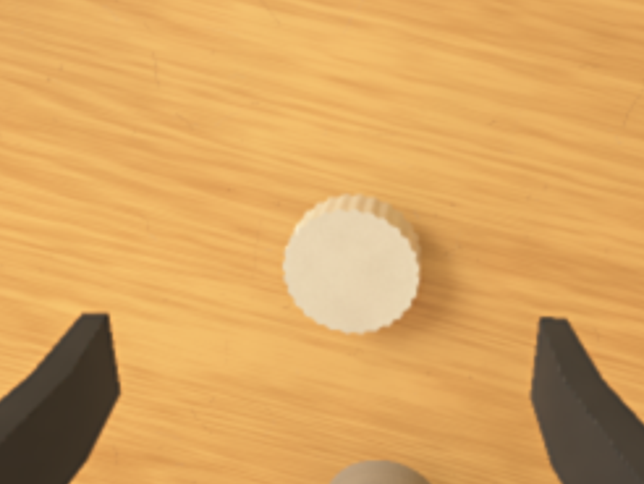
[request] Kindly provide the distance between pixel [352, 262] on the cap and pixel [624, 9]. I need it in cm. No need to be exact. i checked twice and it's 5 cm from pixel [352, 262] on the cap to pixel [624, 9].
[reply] It comes to 5 cm.
